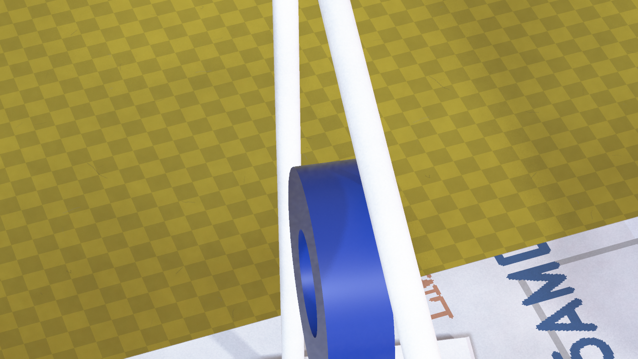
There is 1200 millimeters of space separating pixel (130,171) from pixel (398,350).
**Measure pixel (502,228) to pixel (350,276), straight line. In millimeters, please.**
around 1497 millimeters

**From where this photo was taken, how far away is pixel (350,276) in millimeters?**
around 641 millimeters

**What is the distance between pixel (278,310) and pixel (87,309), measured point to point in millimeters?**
around 174 millimeters

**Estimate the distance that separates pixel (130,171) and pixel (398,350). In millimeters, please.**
1200 millimeters

